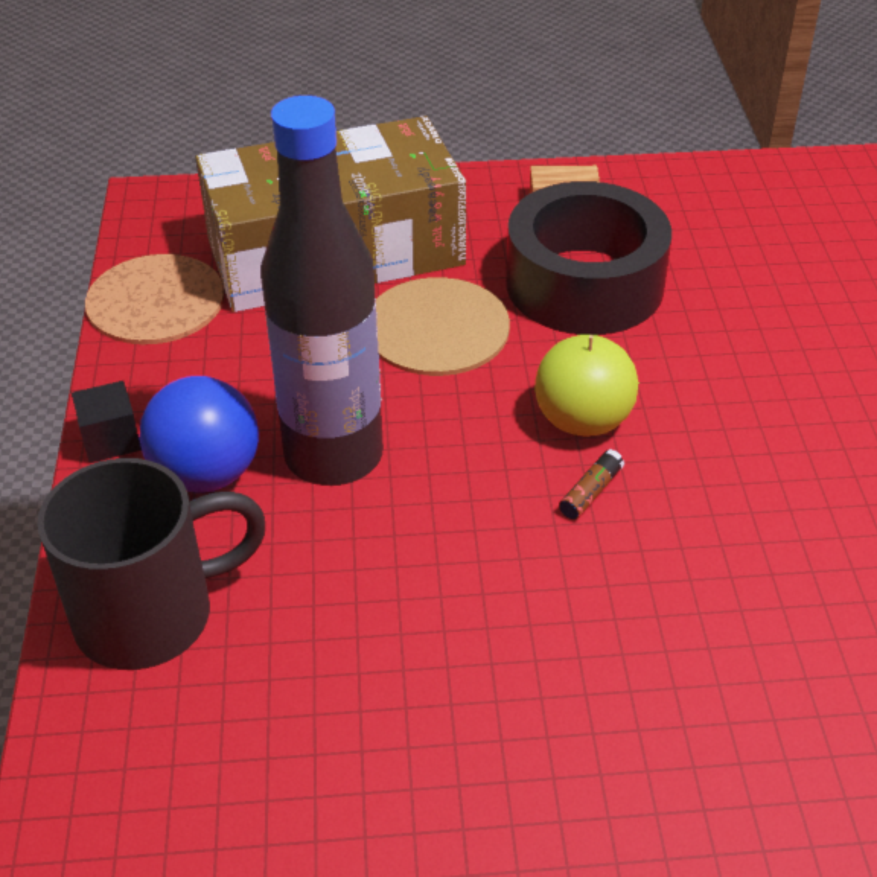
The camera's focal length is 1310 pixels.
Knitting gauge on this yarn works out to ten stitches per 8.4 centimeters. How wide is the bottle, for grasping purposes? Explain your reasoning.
Depth ≈ 68.6 cm
Edges: (264, 293), (374, 287)
Span in pixels = √((374 − 264)² + (293 − 287)²) = 110 px
Physical span = depth × span in pixels / focal length = 68.6 × 110 / 1310 = 5.8 cm
